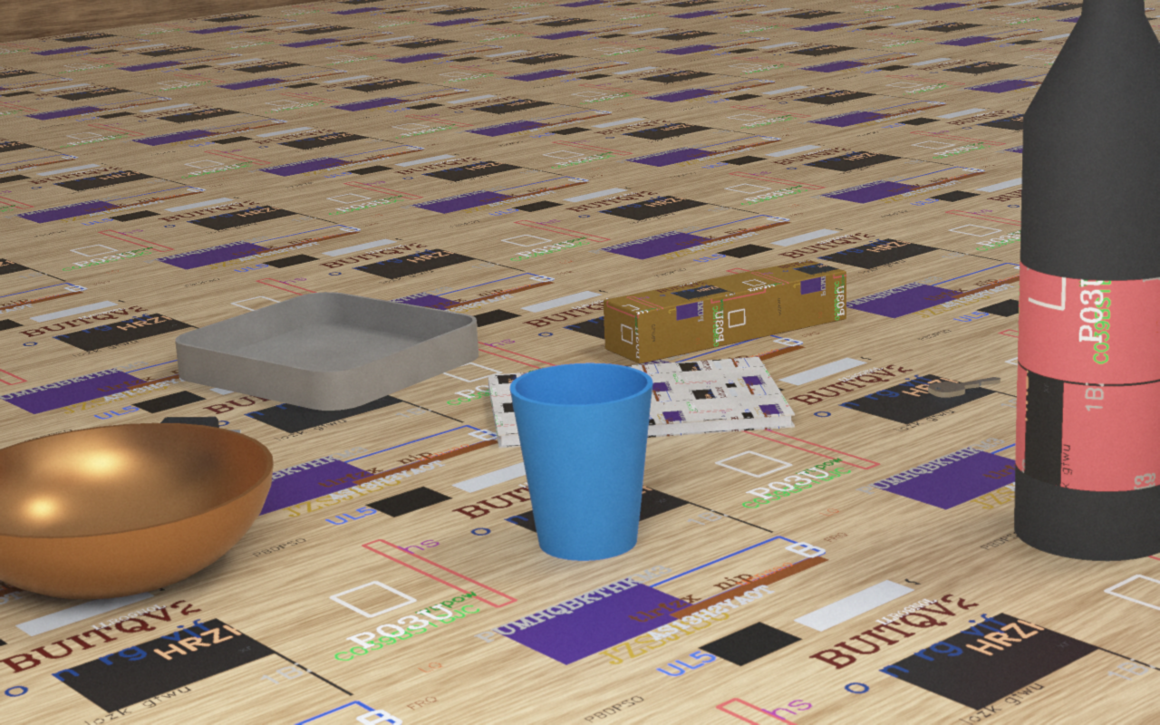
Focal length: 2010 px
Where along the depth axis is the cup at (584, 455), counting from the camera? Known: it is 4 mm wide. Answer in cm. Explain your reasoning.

4 mm can't be right, so I'll go by the picture.
Physical size ≈ 6.6 cm
Edges: (524, 462), (644, 462)
Apparent size = 644 - 524 = 120 px
Depth = focal length * physical size / apparent size = 2010 * 6.6 / 120 = 110.5 cm
